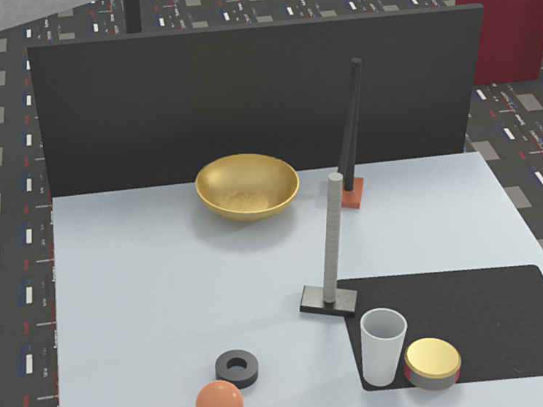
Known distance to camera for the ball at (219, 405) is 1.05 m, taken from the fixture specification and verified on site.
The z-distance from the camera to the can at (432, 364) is 1.13 m.
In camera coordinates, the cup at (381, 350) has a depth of 1.09 m.
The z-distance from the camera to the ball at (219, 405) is 1.05 m.
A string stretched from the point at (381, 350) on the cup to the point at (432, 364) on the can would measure 0.07 m.
